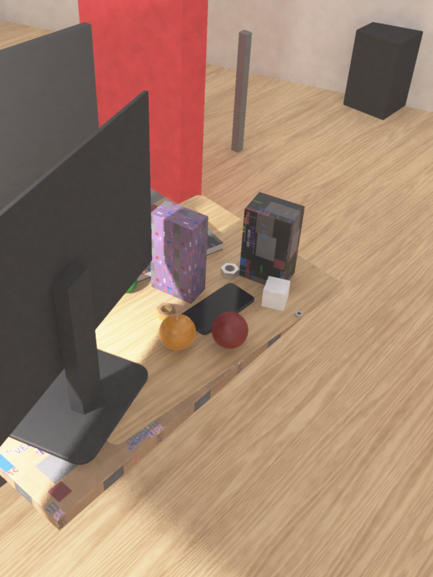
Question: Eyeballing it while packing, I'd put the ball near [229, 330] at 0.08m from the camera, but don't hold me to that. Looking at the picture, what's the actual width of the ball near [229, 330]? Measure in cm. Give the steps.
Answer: Depth ≈ 122.5 cm
Edge pixels: (211, 330), (248, 330)
Apparent size = 248 - 211 = 37 px
Focal length ≈ 690 px
Actual size = depth * apparent size / focal length = 122.5 * 37 / 690 = 6.6 cm
